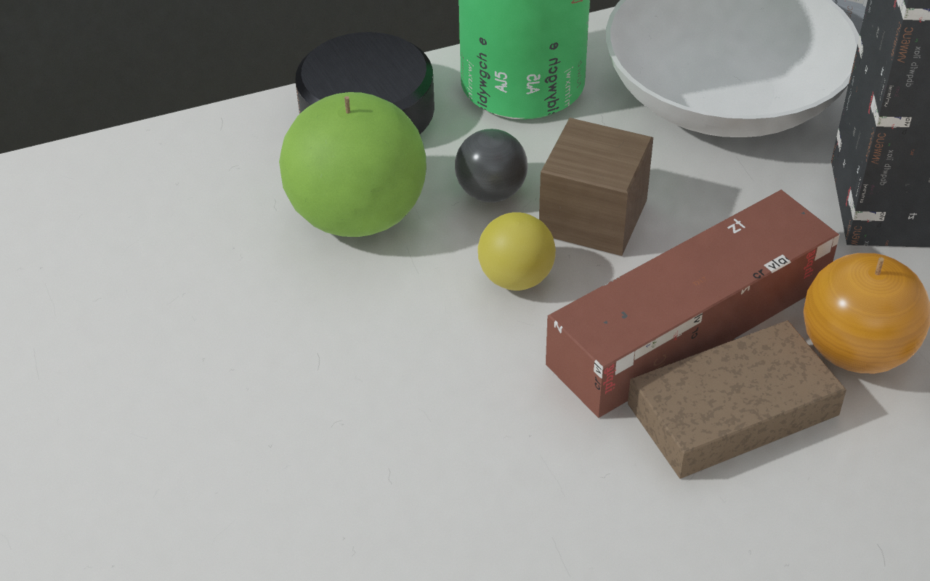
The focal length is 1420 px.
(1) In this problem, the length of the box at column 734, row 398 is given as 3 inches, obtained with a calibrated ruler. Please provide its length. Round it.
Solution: 3 inches.
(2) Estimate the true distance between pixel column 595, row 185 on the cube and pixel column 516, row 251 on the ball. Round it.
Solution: Approx. 2 inches.
